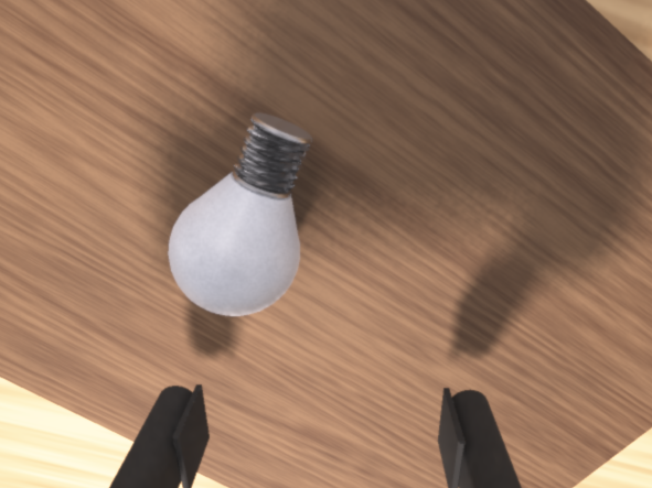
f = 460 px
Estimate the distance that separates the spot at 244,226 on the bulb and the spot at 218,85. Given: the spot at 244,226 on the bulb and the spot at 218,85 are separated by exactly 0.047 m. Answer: 0.047 m
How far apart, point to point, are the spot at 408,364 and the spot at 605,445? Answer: Straight line: 0.093 m.
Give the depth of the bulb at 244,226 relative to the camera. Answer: That's 0.121 m.
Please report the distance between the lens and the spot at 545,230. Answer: The camera is 0.152 m from the spot at 545,230.
